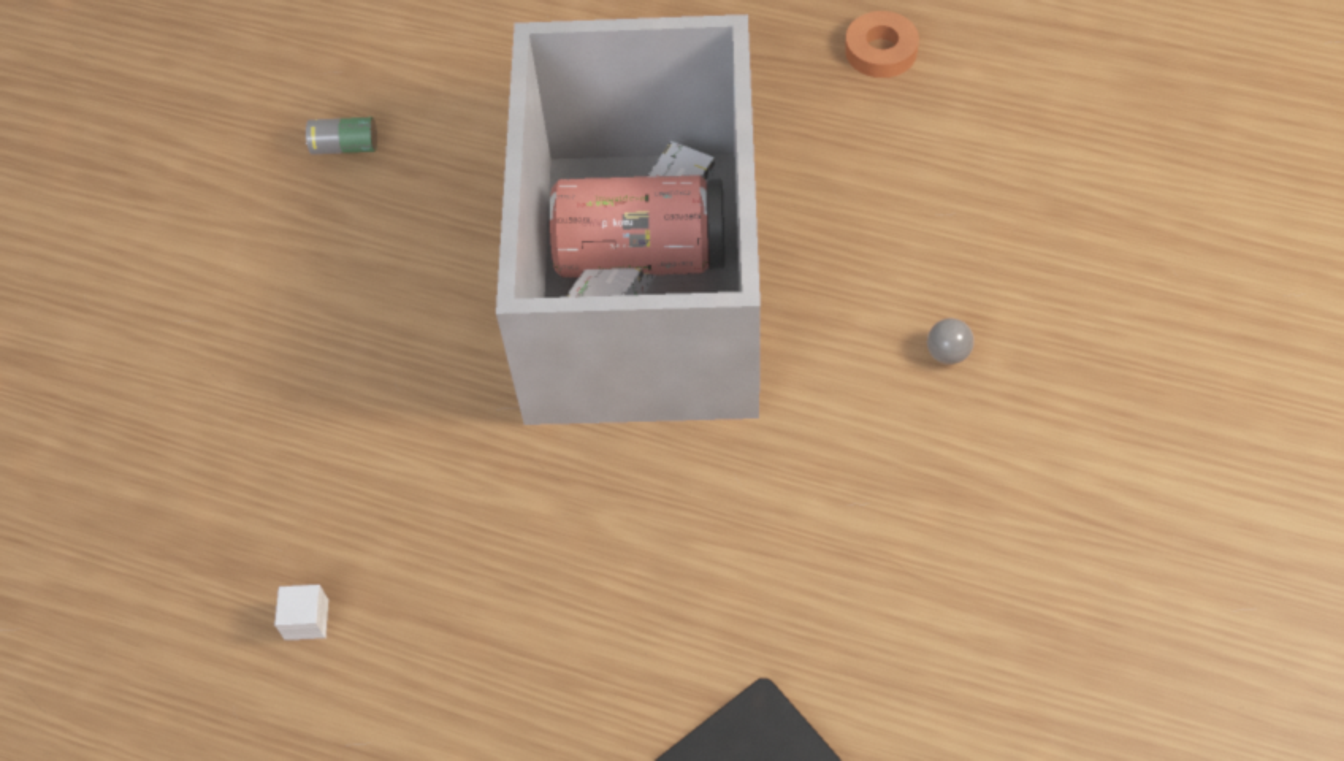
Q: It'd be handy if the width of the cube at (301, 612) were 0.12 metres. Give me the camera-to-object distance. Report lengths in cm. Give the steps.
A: Real span ≈ 3.9 cm
Endpoints: (276, 612), (327, 612)
Span in the image = 327 - 276 = 51 px
Focal length ≈ 1560 px
Depth = focal length · real span / span in the image = 1560 · 3.9 / 51 = 119.3 cm
